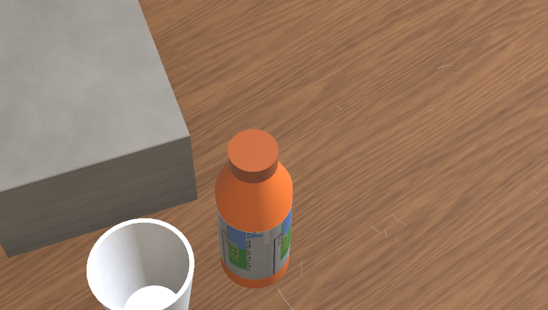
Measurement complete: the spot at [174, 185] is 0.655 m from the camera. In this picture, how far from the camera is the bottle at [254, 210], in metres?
0.557 m
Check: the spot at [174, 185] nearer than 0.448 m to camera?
no
